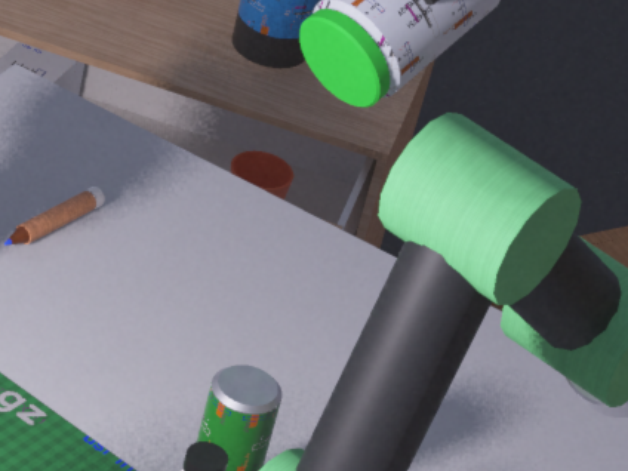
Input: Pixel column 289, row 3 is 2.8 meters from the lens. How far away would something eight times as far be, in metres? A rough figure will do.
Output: 22.4 meters
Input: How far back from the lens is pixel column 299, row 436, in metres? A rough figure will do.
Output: approx. 2 meters
